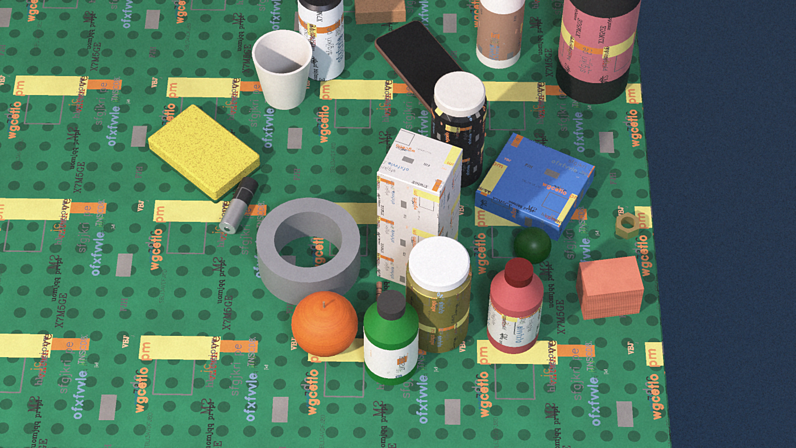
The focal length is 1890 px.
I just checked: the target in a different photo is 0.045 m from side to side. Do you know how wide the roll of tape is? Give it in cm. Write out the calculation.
Depth ≈ 209.5 cm
Endpoints: (258, 255), (359, 245)
Span in the image = sqrt((359 - 258)^2 + (255 - 245)^2) = 101 px
Actual span = depth * span in the image / focal length = 209.5 * 101 / 1890 = 11.2 cm
